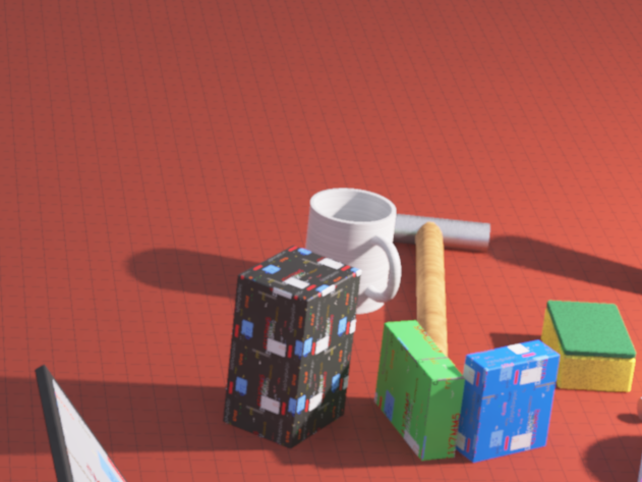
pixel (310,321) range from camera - 215 cm
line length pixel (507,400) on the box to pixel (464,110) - 75 cm
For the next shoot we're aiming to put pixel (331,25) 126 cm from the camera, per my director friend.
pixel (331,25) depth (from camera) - 309 cm
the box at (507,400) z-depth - 219 cm
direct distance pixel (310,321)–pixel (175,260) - 36 cm
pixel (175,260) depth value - 248 cm
